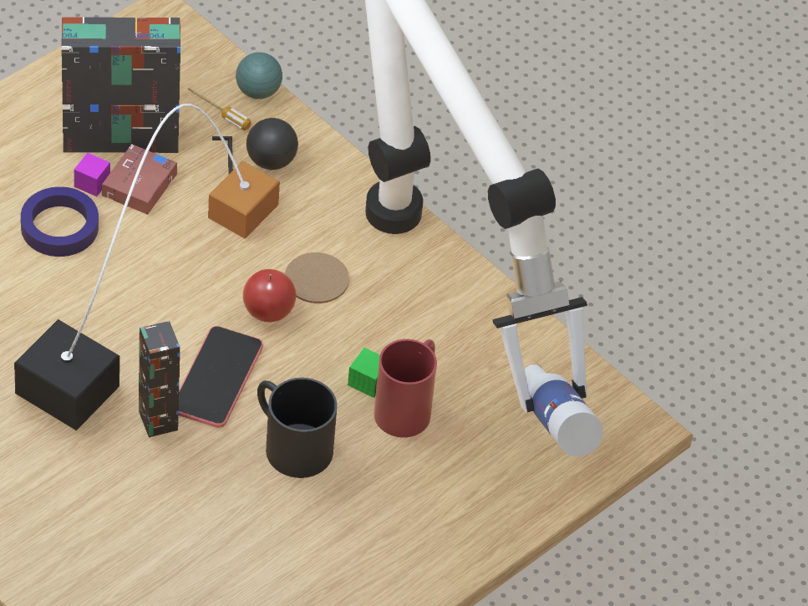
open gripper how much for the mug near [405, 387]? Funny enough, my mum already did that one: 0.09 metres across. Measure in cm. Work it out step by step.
True size ≈ 9.0 cm, as given
There's nothing to calculate: the width is 9.0 cm.
